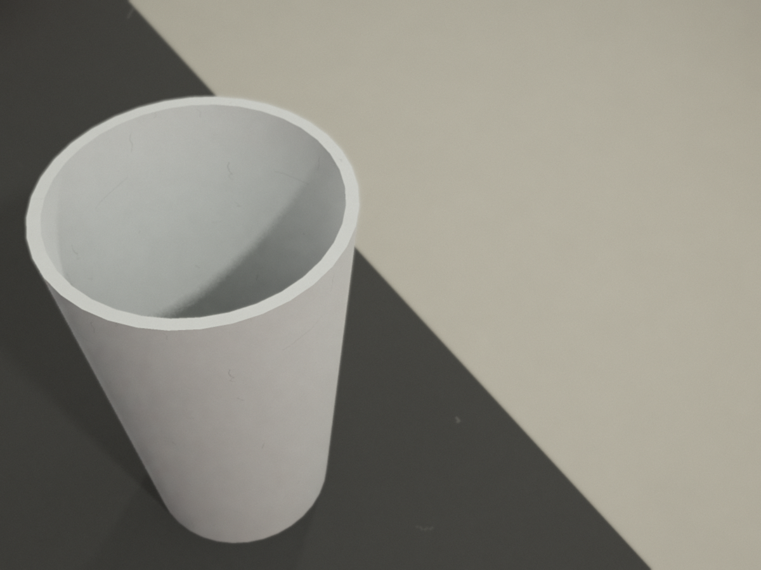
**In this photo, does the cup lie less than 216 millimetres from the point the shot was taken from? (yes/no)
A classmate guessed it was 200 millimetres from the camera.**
No.

